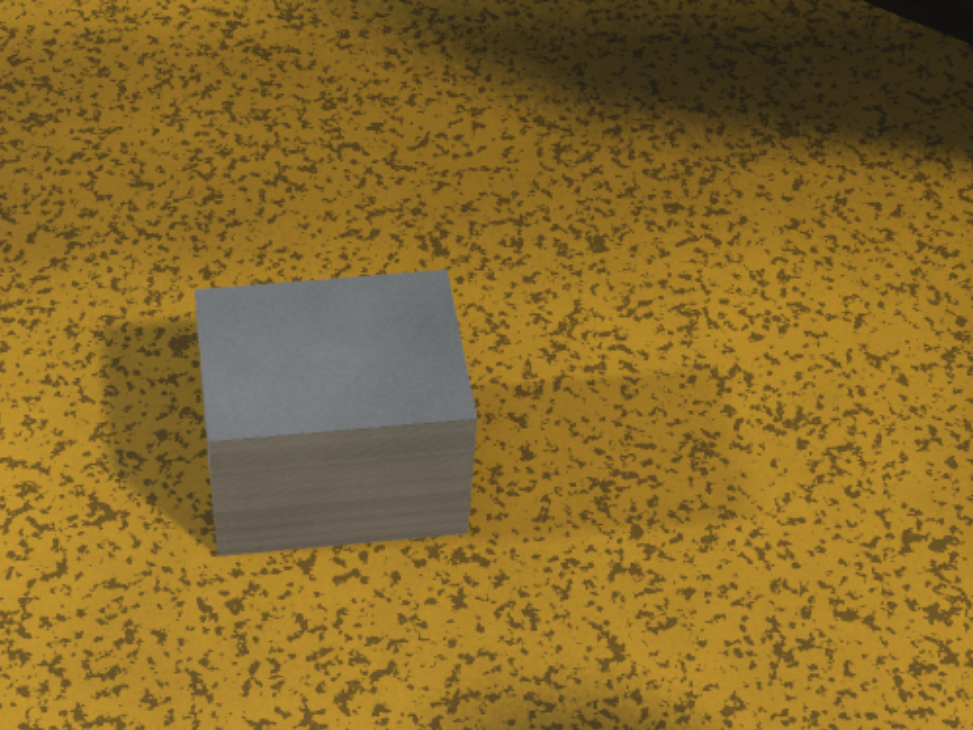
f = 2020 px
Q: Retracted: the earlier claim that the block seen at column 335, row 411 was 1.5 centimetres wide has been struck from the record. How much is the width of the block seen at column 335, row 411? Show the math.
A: Distance ≈ 33.9 cm
Endpoints: (205, 423), (472, 398)
Size in pixels = √((472 - 205)² + (423 - 398)²) = 268 px
True size = distance · size in pixels / focal length = 33.9 · 268 / 2020 = 4.5 cm
